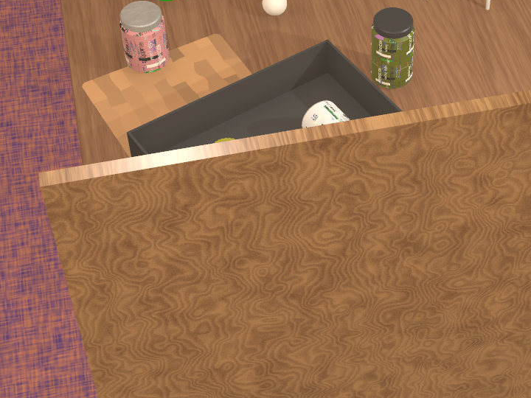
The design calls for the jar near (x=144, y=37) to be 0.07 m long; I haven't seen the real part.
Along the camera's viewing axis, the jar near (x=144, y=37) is 2.08 m out.
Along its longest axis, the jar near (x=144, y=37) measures 0.12 m.
